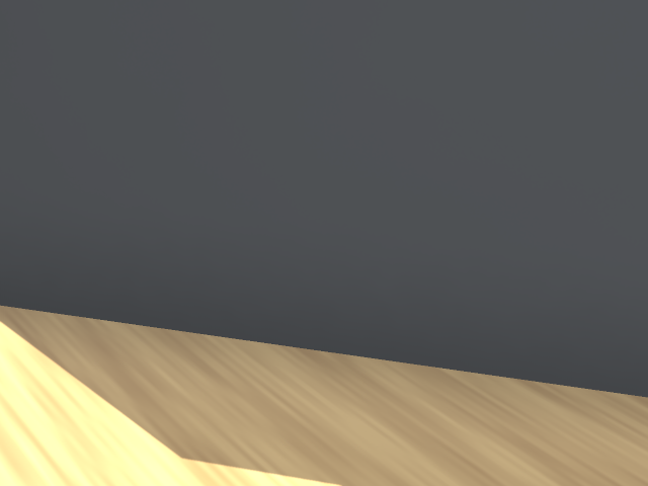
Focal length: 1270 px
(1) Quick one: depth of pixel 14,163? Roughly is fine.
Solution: Approximately 15 in.
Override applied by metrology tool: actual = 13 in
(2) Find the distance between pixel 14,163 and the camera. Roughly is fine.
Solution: 13 in.
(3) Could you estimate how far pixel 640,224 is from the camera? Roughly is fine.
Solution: Approximately 11 in.
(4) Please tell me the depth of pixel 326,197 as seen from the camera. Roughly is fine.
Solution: Approximately 12 in.
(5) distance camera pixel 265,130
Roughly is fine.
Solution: Approximately 12 in.
